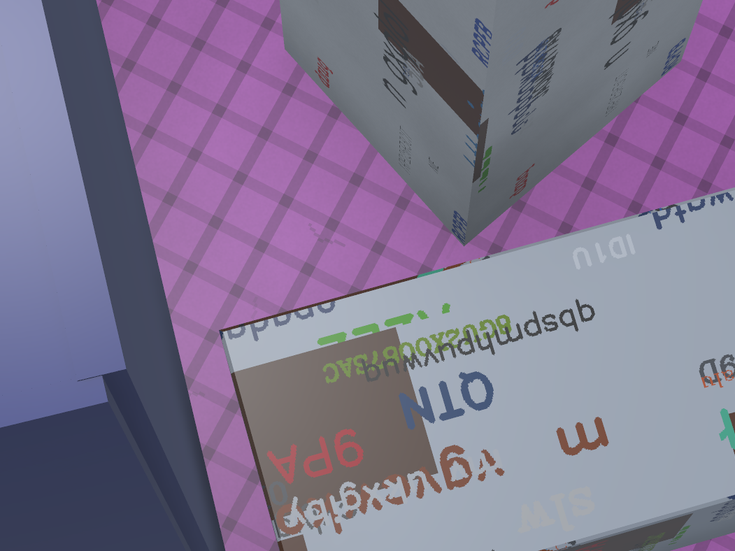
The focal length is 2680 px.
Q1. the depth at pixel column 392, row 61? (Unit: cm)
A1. Depth: 58.6 centimeters.

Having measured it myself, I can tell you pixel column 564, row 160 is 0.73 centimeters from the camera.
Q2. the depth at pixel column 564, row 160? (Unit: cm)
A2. About 66.8 centimeters, going by the photo. Is 0.73 centimeters a typo?

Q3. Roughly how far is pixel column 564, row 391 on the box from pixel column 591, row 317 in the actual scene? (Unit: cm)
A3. It comes to 1.8 centimeters.

